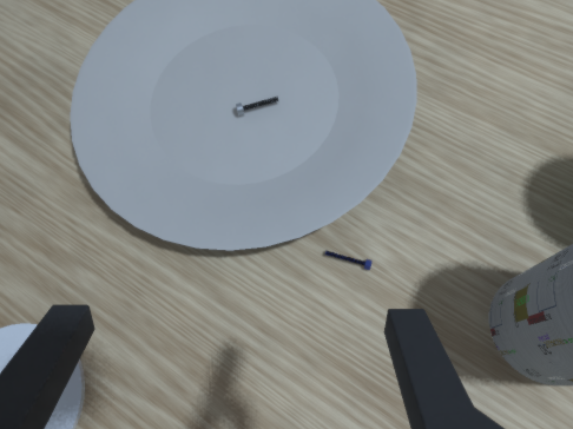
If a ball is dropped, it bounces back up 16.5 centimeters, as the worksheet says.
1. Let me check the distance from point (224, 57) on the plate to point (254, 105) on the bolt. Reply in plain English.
Close to 6 centimeters.
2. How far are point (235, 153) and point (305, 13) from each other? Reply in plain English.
I get 13.8 centimeters.
